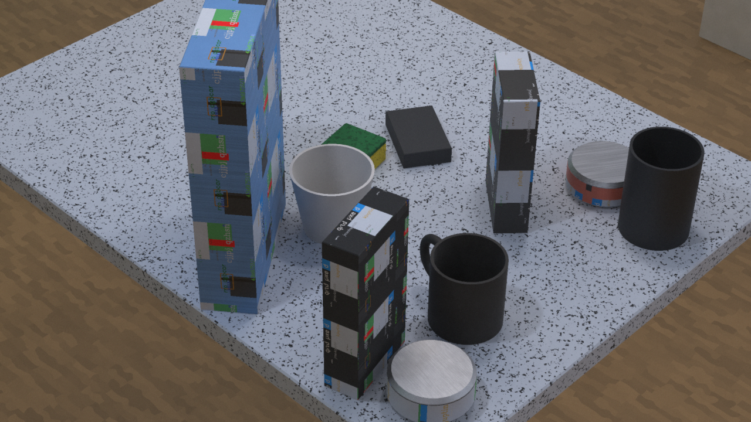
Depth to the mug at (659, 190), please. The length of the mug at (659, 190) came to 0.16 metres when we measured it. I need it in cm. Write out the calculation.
Actual size = 16.0 cm (given)
Edges: (651, 249), (670, 127)
Size in the image = √((670 − 651)² + (249 − 127)²) = 123 px
Focal length ≈ 1470 px
Depth = focal length × actual size / size in the image = 1470 × 16.0 / 123 = 191.2 cm
